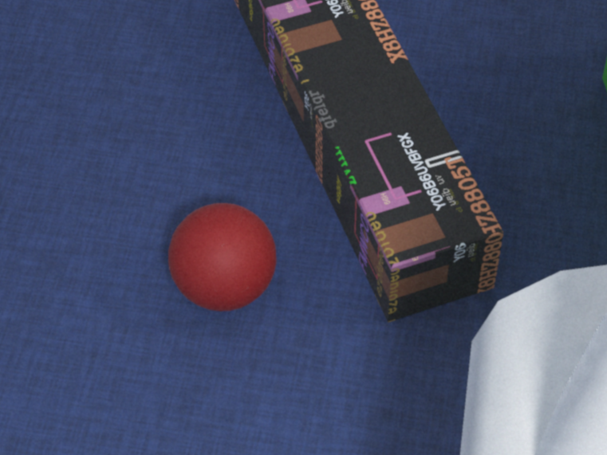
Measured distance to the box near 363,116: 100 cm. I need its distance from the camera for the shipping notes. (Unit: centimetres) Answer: 100
